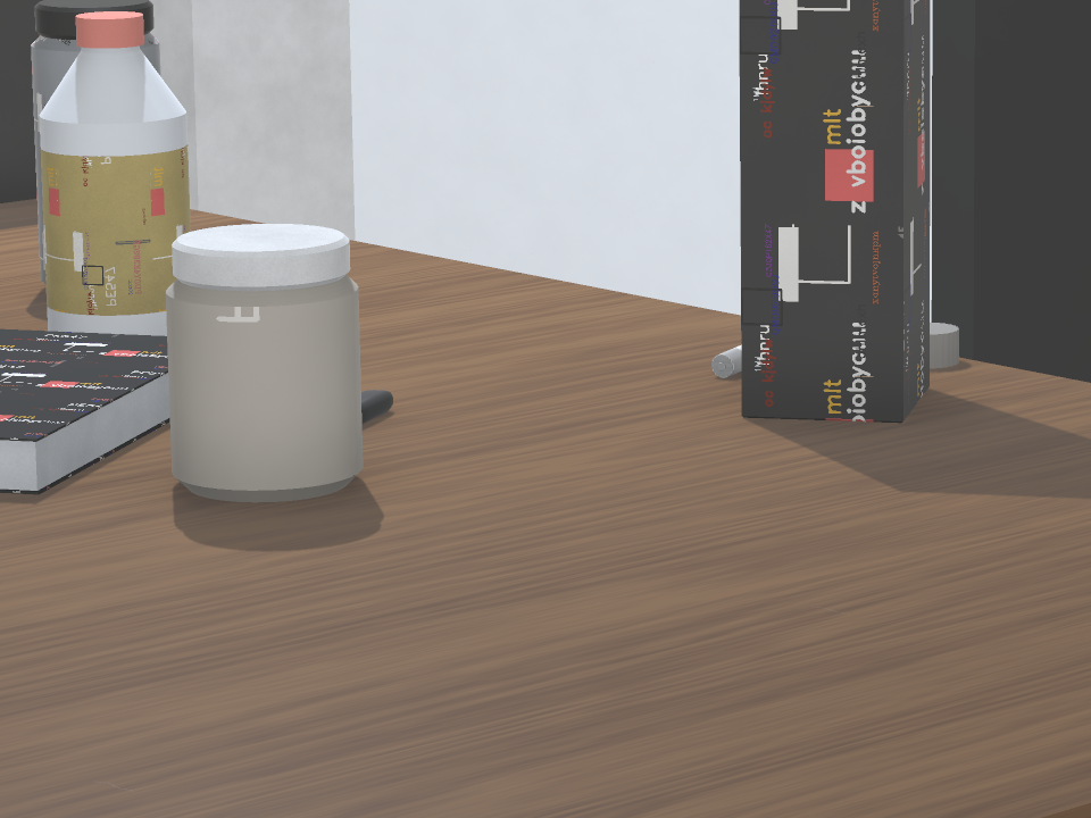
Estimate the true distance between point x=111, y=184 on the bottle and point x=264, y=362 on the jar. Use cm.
33 centimetres
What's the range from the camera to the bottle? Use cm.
192 centimetres
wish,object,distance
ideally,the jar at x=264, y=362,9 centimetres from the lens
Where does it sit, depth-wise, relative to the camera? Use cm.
162 centimetres
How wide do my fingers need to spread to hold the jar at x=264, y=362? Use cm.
7 centimetres
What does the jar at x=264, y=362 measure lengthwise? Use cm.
11 centimetres
